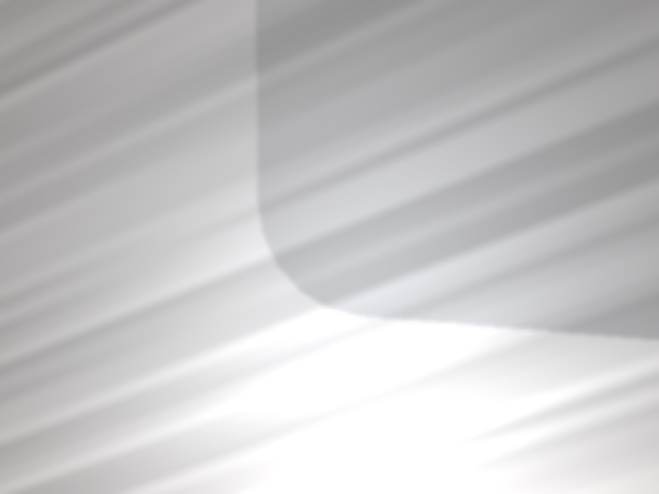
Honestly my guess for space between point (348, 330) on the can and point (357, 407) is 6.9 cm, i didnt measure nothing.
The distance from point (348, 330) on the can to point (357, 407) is 0.3 cm.
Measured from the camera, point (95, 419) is 4 cm away.
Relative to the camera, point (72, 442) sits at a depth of 4 cm.
